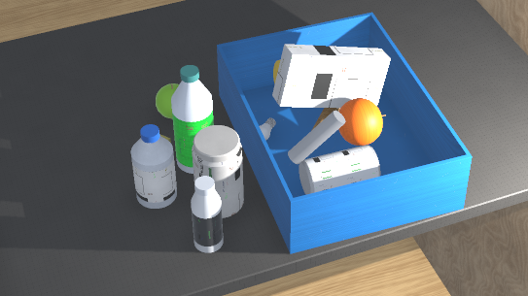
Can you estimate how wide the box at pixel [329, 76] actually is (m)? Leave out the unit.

0.1

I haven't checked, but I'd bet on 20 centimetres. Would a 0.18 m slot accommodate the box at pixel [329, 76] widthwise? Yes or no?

yes

